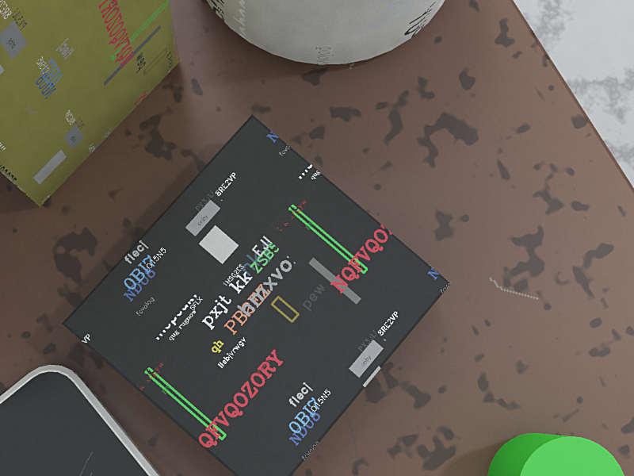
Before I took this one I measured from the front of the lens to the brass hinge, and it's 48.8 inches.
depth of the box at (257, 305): 11 inches.
